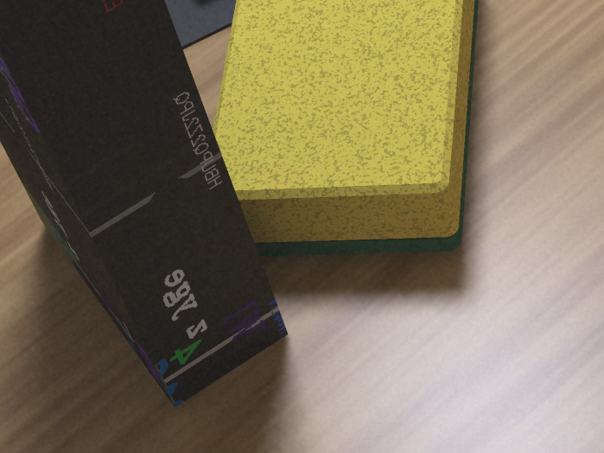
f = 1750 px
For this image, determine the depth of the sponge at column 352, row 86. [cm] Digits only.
52.5
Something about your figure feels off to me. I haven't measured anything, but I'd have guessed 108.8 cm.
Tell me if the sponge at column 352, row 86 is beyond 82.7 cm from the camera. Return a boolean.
false
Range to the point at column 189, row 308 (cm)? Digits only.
48.2
